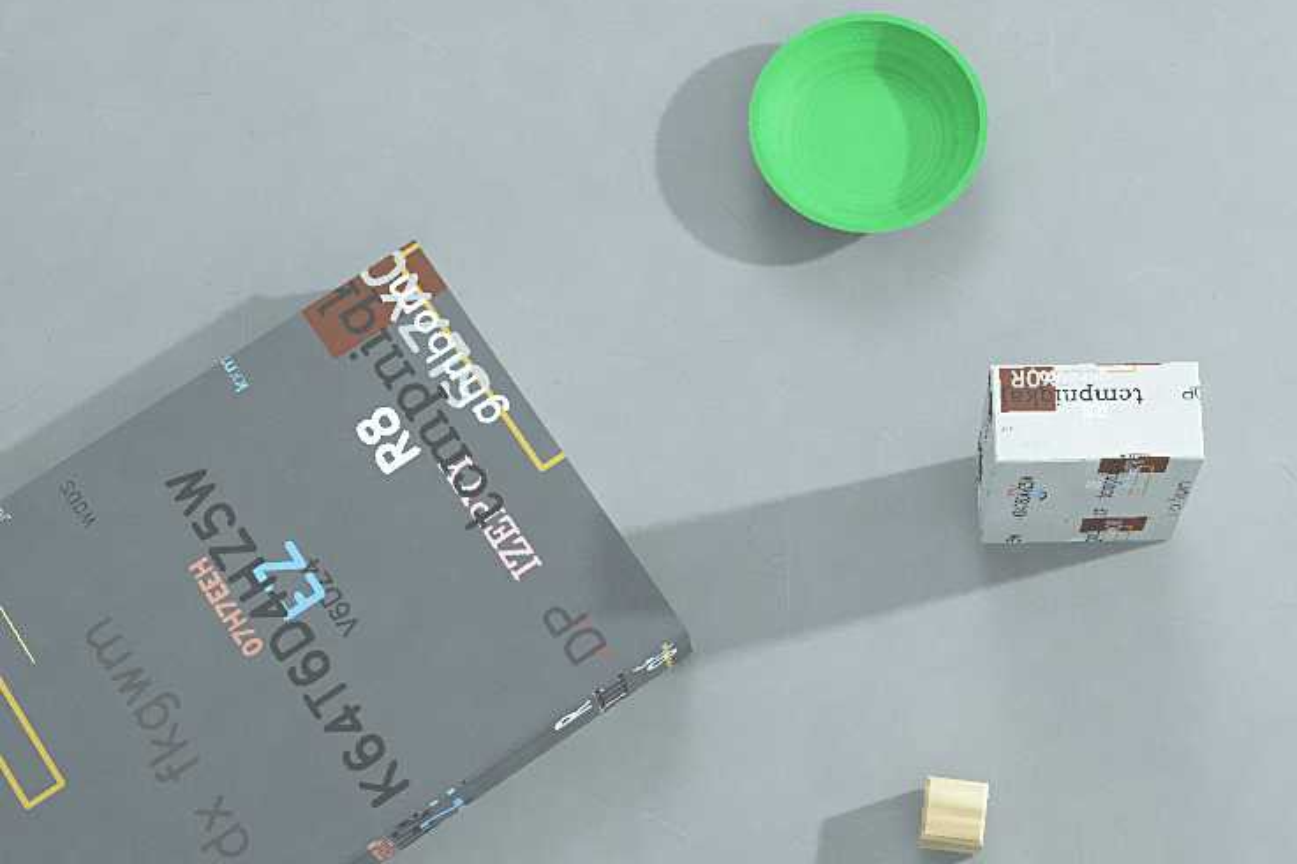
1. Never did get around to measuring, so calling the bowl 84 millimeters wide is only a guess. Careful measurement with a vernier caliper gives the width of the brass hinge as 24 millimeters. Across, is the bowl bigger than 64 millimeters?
Yes
